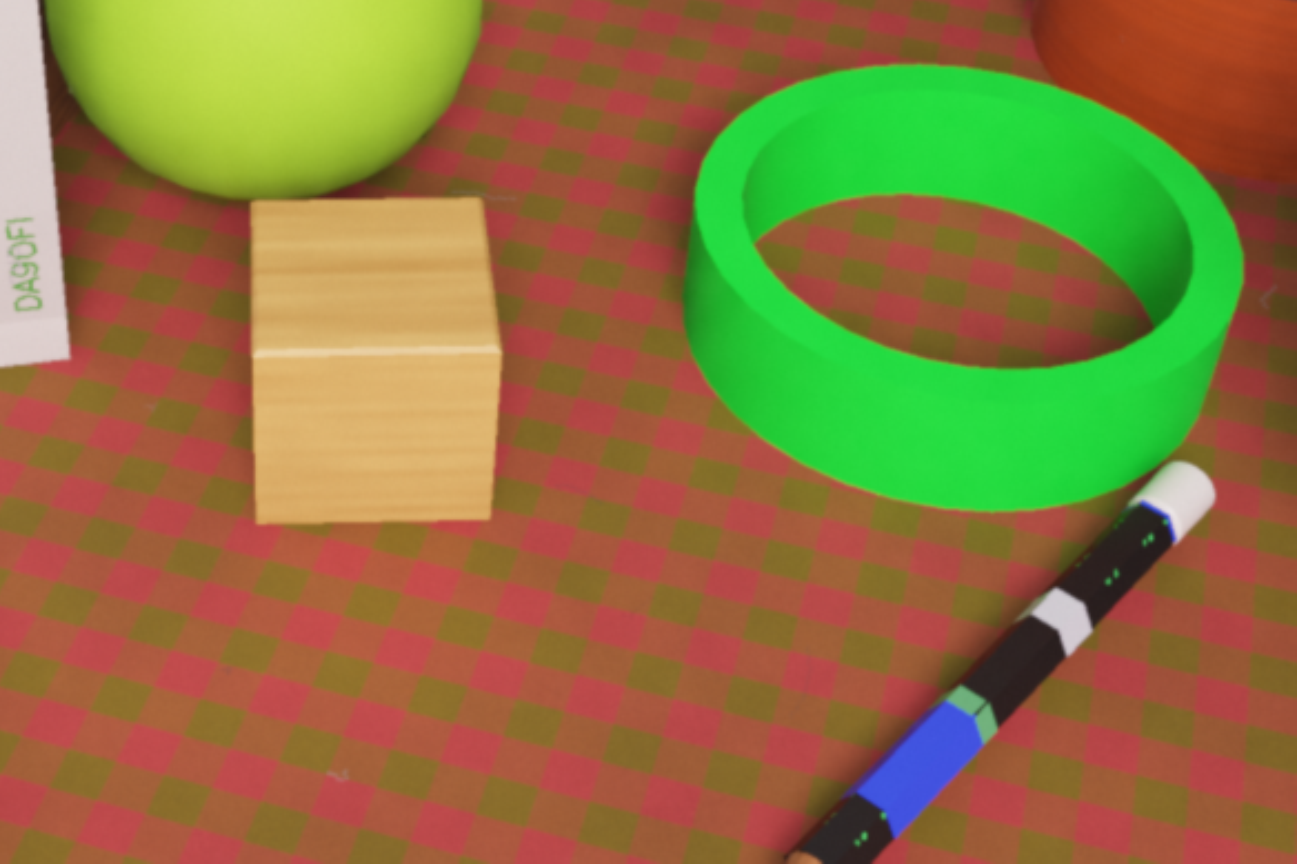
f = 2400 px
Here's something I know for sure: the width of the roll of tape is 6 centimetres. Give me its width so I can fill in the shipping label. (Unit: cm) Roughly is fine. 6
